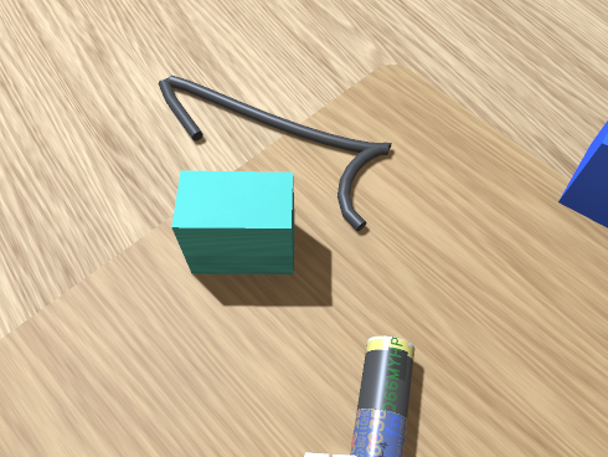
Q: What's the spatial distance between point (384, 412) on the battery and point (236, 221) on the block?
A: 9.8cm
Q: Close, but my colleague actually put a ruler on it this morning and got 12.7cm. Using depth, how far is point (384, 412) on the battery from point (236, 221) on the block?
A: 12.7cm
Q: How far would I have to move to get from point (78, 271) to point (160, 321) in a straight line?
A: 6.5cm
